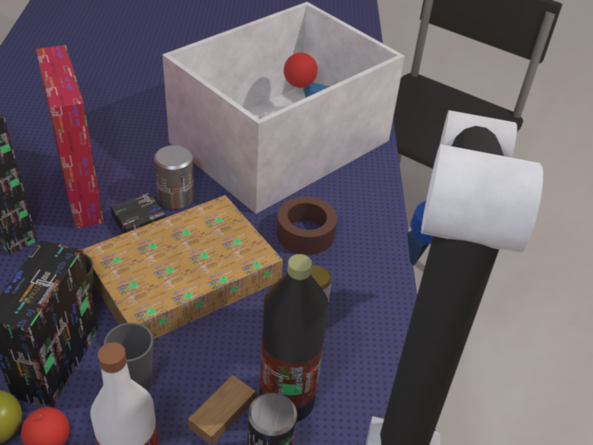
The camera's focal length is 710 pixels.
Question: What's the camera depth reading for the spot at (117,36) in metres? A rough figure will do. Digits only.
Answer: 1.9

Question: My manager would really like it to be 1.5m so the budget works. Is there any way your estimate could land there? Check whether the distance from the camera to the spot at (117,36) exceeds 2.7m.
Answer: no

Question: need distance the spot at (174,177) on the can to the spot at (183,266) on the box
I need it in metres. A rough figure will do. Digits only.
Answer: 0.2

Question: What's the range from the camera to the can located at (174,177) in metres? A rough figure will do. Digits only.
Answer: 1.4

